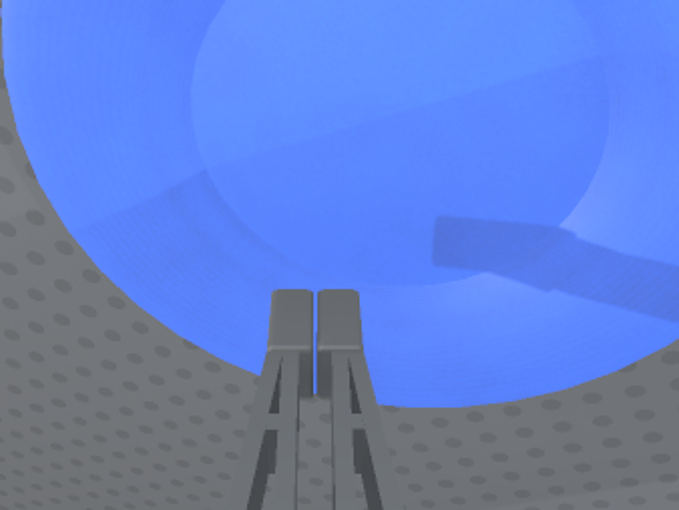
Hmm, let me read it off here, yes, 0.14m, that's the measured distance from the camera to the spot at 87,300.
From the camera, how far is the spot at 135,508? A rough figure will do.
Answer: Roughly 0.21m.
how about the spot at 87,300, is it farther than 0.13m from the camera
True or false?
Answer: True.
